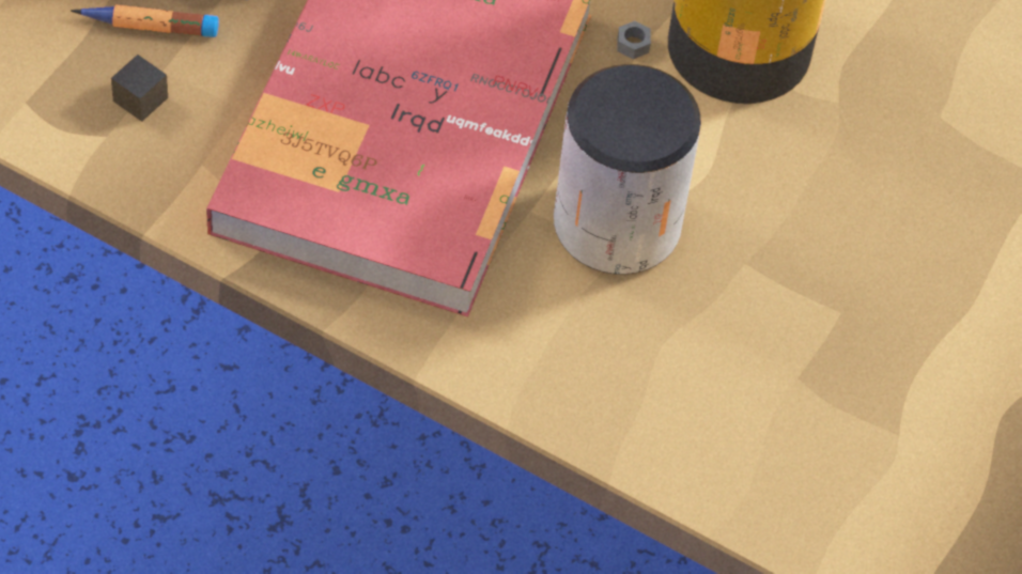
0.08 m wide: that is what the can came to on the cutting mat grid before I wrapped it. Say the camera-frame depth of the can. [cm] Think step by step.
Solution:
True size ≈ 8.0 cm (as stated)
Edge pixels: (562, 160), (691, 178)
Size in pixels = √((691 - 562)² + (178 - 160)²) = 130 px
Focal length ≈ 2850 px
Distance = focal length × true size / size in pixels = 2850 × 8.0 / 130 = 175.4 cm
